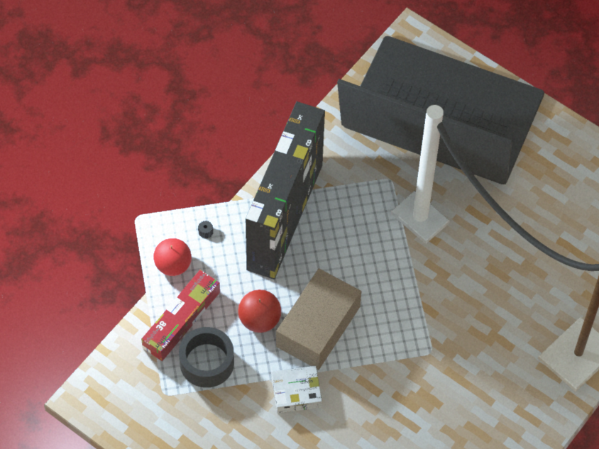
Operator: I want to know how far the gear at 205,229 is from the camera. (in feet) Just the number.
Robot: 11.9
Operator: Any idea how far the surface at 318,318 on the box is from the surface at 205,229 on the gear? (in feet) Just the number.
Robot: 1
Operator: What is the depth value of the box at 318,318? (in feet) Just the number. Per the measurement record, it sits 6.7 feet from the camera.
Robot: 6.7
